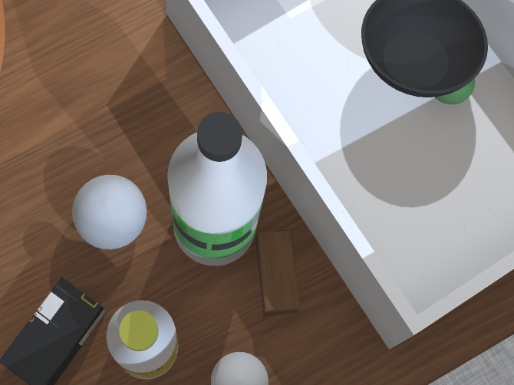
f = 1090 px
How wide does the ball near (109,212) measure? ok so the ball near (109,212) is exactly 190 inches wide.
I think there's been a mix-up: it looks like 2.5 inches, not 190 inches.

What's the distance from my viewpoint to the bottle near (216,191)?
31.1 inches

